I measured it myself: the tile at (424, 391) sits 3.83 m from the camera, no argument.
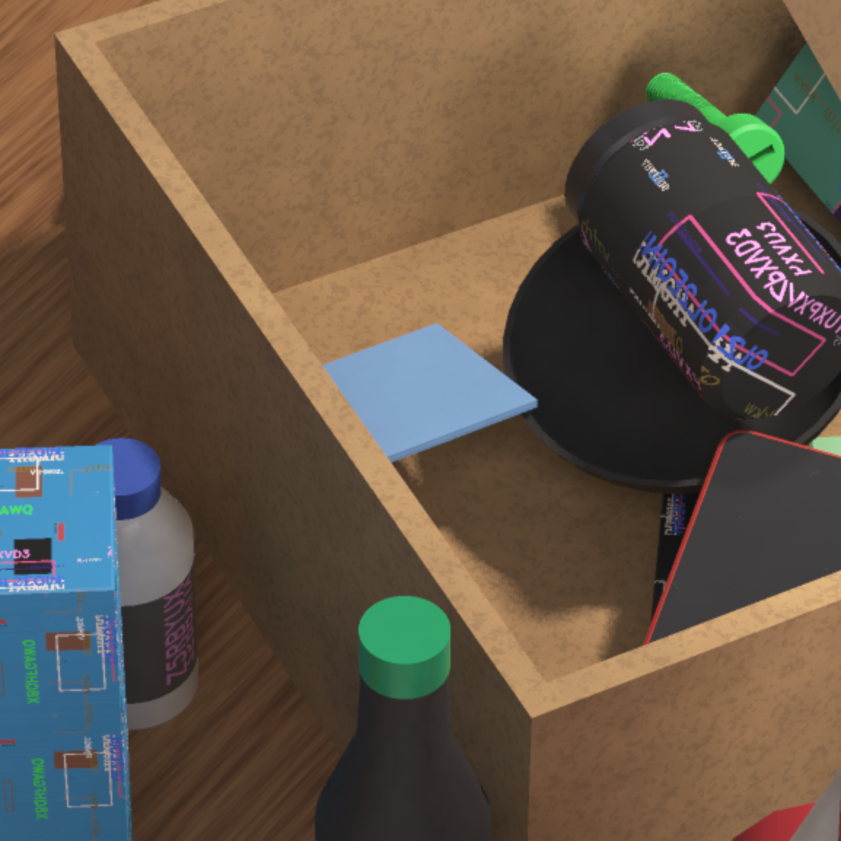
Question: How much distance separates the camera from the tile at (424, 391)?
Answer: 3.83 m

